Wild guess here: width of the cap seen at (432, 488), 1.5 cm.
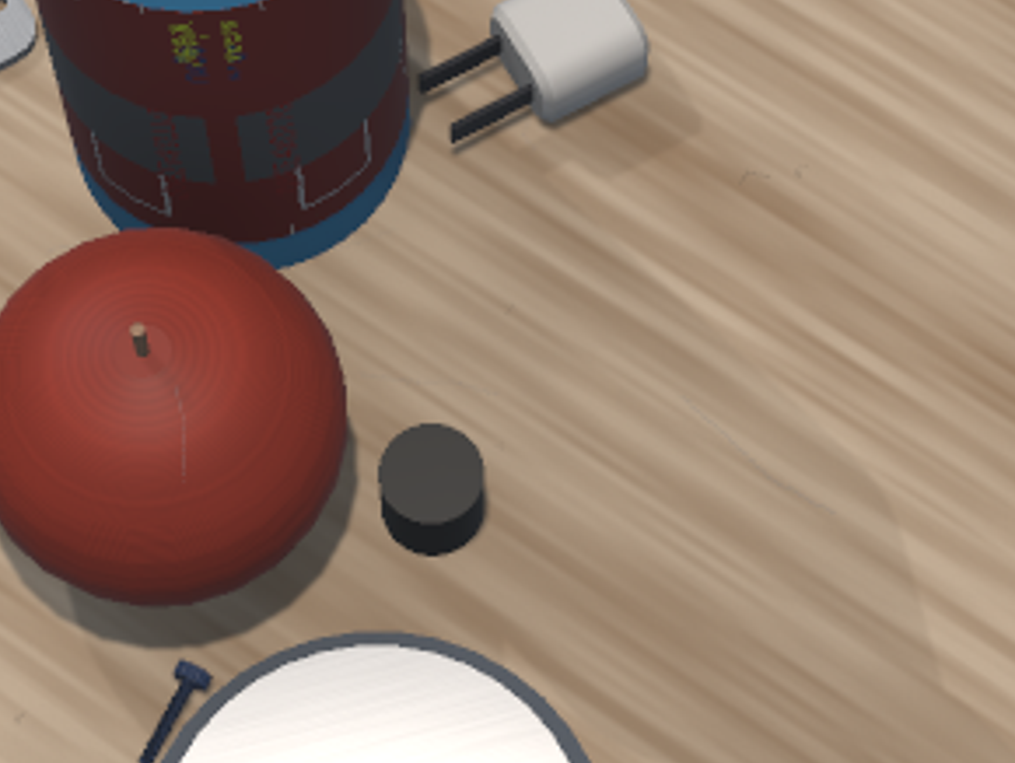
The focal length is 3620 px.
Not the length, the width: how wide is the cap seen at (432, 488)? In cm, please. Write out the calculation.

Depth ~ 68.1 cm
Endpoints: (379, 490), (484, 490)
Size in the image = 484 - 379 = 105 px
Physical size = depth * size in the image / focal length = 68.1 * 105 / 3620 = 2.0 cm
